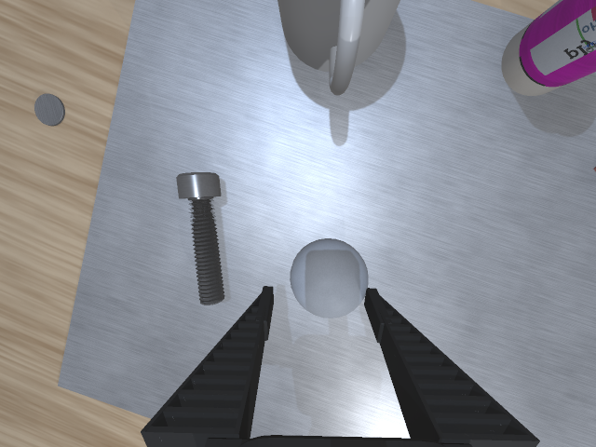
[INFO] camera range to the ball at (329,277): 14.4 cm
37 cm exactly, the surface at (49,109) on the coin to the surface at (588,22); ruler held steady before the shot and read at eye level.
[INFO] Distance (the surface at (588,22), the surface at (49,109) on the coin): 37 cm
